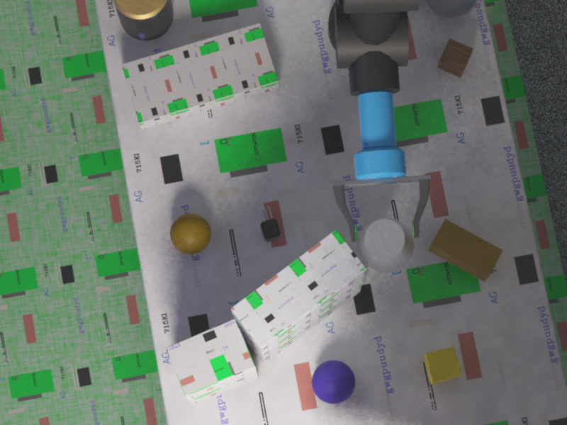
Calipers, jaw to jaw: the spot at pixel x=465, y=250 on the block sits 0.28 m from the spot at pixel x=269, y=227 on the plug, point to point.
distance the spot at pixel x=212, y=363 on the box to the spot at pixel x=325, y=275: 0.19 m
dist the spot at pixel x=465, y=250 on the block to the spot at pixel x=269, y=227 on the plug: 0.28 m
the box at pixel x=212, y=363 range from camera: 2.3 m
